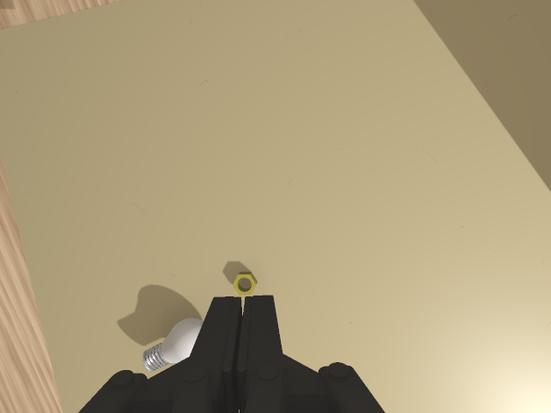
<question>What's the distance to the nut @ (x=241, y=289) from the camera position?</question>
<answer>24.5 centimeters or so.</answer>
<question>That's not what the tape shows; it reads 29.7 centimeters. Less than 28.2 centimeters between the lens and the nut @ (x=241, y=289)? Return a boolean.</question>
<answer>False</answer>
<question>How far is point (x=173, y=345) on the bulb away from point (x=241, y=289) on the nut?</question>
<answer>6.2 centimeters</answer>
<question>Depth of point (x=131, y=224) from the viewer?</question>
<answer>The depth is 30.4 centimeters.</answer>
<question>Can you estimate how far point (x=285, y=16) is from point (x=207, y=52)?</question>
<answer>It comes to 6.1 centimeters.</answer>
